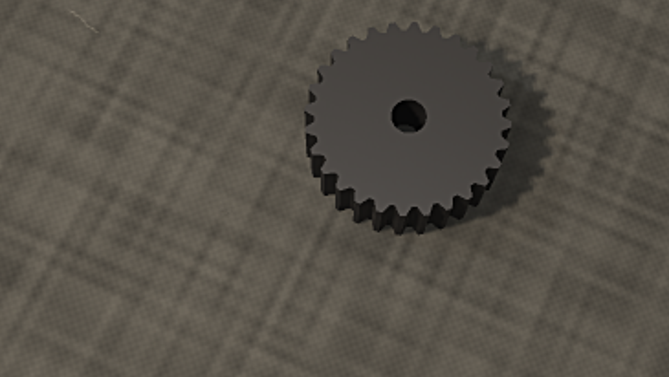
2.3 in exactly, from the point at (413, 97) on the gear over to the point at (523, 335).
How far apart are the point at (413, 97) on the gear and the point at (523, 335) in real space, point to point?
2.3 in
